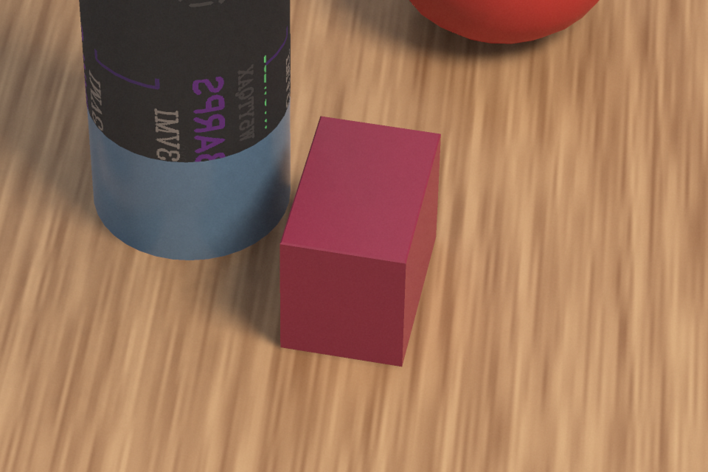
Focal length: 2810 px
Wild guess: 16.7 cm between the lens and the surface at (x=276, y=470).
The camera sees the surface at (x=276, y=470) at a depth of 77.6 cm.
